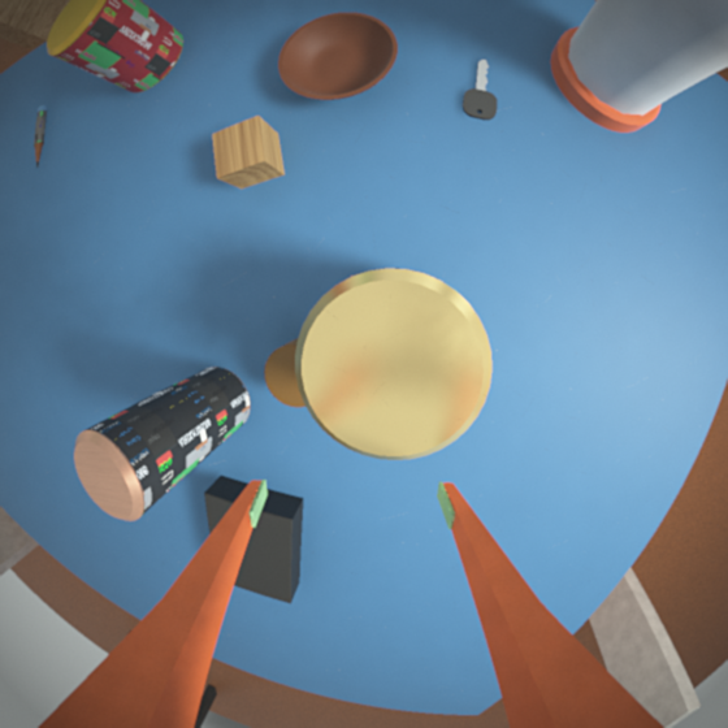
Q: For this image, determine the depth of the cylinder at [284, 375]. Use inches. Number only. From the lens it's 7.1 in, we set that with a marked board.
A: 7.1
